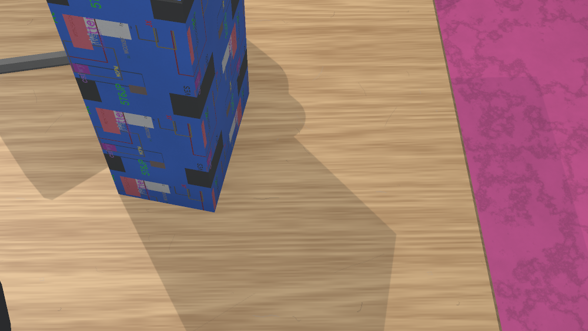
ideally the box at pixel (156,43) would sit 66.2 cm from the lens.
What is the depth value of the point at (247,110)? Approx. 44.8 cm.
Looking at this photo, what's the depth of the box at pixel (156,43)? Approx. 29 cm.
